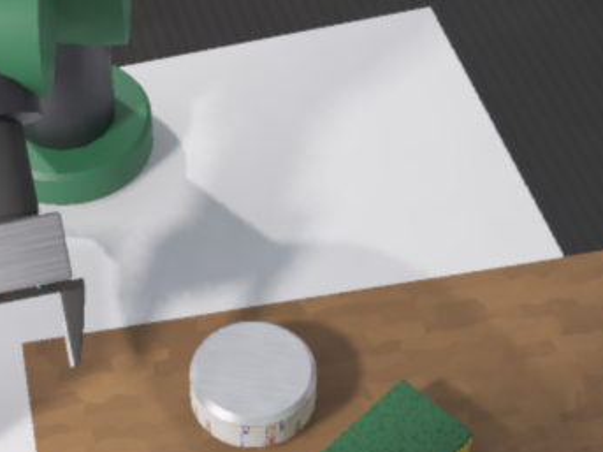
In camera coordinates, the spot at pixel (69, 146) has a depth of 1170 millimeters.
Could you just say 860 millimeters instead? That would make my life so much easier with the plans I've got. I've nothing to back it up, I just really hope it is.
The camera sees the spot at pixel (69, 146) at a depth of 1170 millimeters.
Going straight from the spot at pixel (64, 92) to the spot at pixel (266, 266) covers 194 millimeters.
